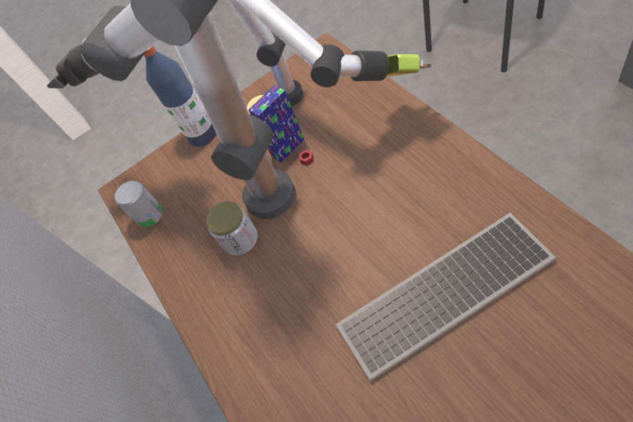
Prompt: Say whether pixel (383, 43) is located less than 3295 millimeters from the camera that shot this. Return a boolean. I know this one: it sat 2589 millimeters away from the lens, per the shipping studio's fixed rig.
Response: true

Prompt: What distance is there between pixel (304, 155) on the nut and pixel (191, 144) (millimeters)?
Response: I get 344 millimeters.

